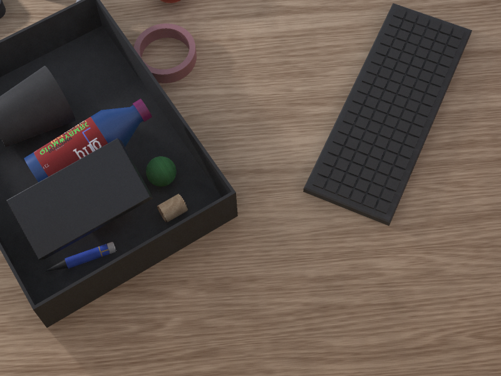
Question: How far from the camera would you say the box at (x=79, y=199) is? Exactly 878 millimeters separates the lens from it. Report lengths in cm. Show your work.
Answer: Distance = 87.8 cm (your figure)
Answer: 87.8 cm
